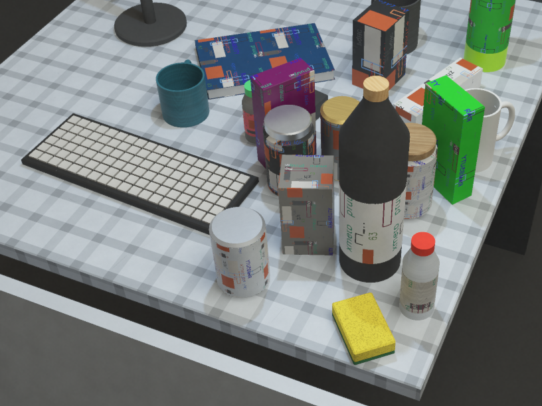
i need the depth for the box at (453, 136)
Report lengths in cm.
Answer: 122 cm.
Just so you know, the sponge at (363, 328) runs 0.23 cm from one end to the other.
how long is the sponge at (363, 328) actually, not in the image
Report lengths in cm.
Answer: Roughly 9 cm. The 0.23 cm figure must have the wrong number or unit.
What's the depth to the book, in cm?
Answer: 153.7 cm.
